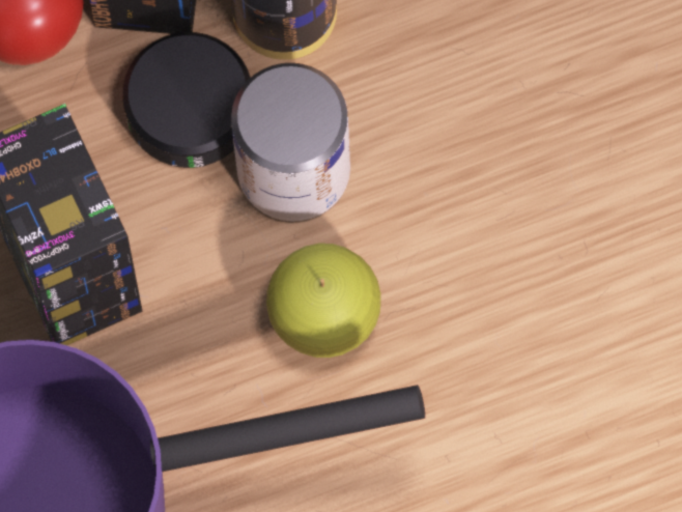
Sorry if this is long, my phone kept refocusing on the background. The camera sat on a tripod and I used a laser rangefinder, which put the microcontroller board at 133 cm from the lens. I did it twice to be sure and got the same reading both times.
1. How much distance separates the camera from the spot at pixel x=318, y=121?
307 cm.
